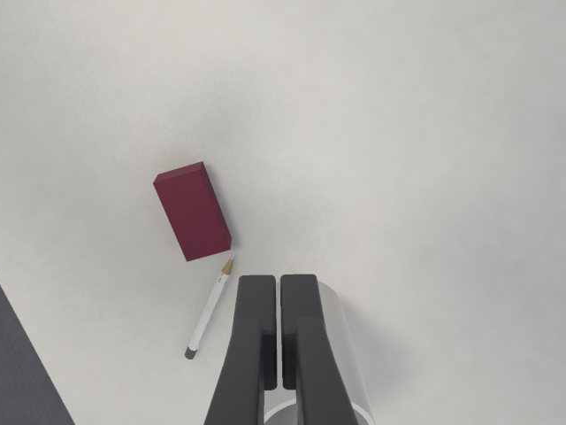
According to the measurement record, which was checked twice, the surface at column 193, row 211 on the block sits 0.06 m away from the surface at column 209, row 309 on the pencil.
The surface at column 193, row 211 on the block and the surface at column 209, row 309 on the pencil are 0.06 m apart.
